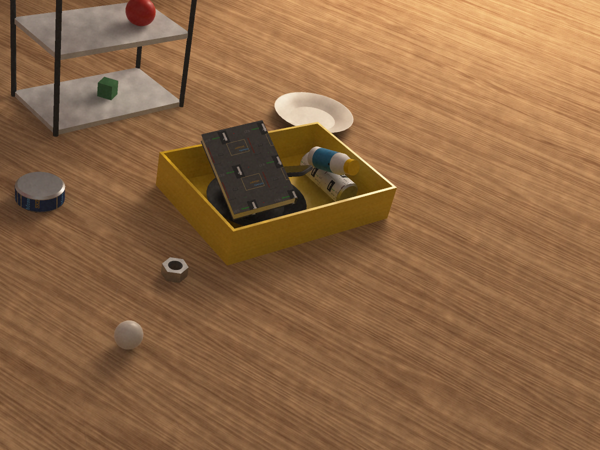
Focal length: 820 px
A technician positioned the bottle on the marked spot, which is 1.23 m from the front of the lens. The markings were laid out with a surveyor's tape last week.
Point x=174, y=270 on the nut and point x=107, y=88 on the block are 0.46 m apart.
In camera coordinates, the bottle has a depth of 1.23 m.
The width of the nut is 0.03 m.
